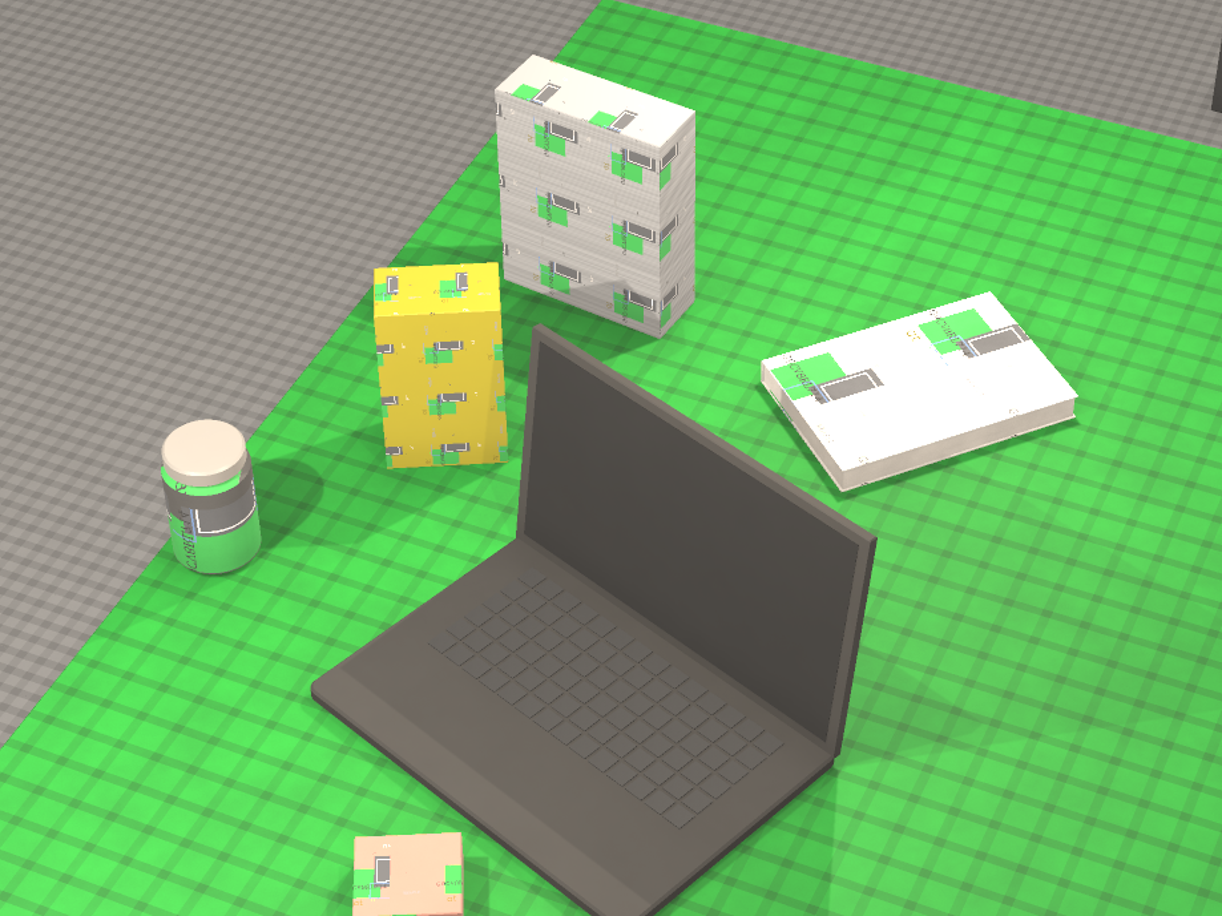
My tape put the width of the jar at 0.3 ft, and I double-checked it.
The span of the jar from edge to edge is 0.3 ft.
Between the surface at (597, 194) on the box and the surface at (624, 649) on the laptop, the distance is 1.9 ft.
